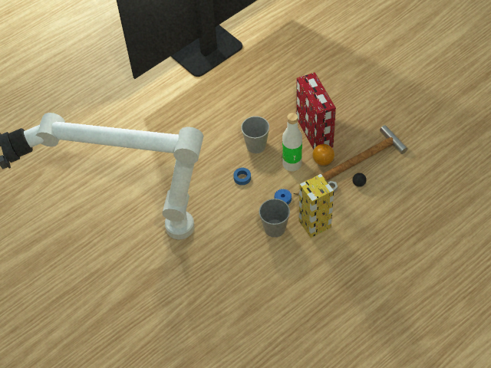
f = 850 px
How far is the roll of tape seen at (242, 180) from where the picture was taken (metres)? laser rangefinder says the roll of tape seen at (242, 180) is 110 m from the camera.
110 m can't be right. It looks like about 2.64 m.
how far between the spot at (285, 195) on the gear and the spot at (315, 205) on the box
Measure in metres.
0.22 m.
